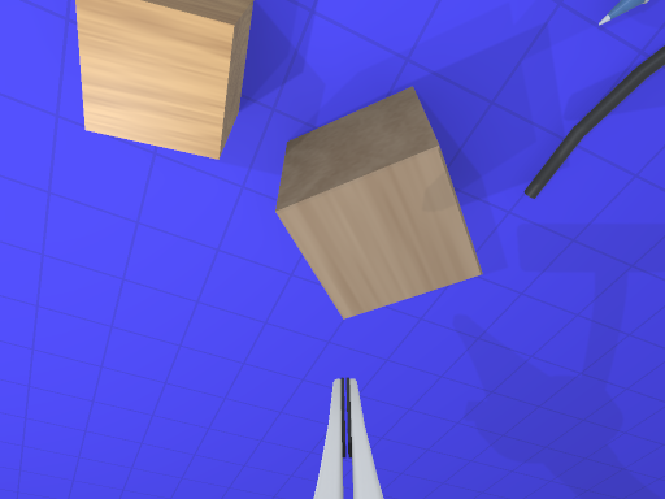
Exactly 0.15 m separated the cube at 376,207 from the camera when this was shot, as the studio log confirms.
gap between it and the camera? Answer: 0.15 m.
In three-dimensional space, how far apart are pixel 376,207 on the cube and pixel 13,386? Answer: 0.285 m.
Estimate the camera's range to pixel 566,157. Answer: 0.196 m.
